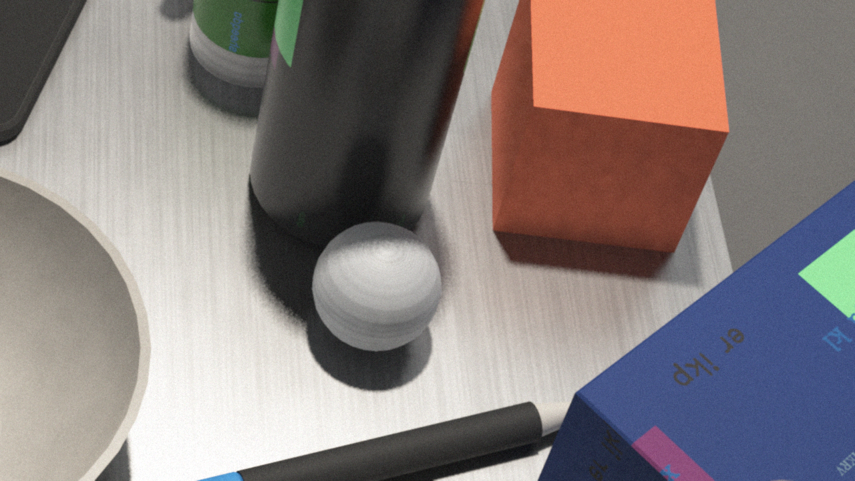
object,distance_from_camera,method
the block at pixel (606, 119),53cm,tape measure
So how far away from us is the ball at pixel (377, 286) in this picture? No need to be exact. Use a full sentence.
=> The z-distance from the camera to the ball at pixel (377, 286) is 51cm.
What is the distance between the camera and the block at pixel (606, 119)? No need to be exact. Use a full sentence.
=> The camera is separated from the block at pixel (606, 119) by 53cm.
